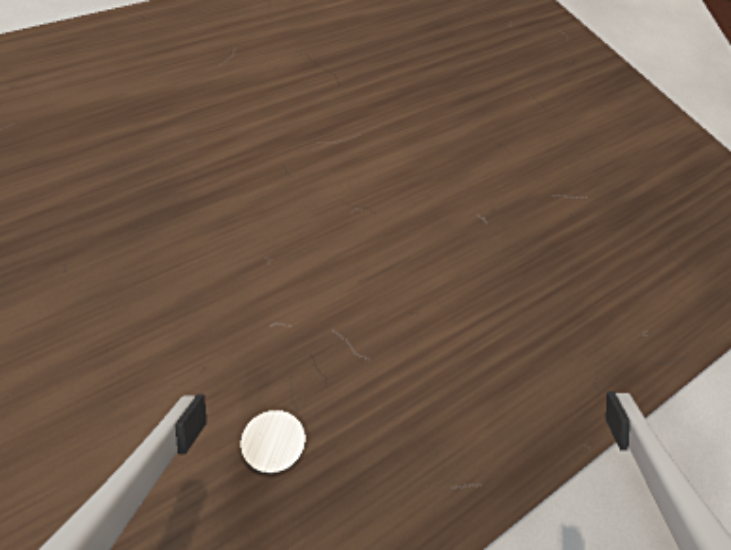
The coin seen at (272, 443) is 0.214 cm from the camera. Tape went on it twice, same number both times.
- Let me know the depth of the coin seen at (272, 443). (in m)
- That 0.214 cm doesn't fit this picture. I'd estimate 0.214m.
